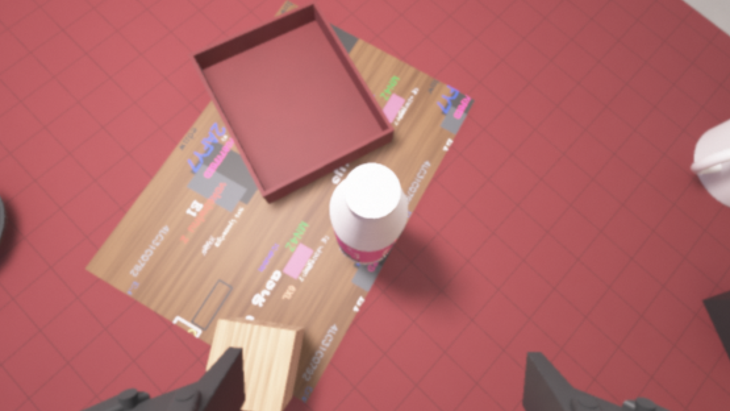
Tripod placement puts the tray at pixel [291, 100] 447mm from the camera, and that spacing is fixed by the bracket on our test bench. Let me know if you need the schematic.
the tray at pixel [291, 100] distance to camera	447mm.
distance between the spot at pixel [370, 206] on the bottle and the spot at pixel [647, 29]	475mm.
